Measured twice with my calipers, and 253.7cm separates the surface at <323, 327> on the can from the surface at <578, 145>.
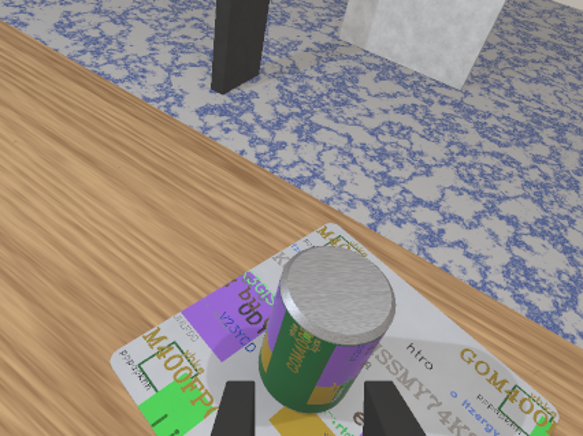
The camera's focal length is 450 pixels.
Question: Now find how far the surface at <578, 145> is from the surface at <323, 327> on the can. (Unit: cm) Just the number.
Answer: 253.7

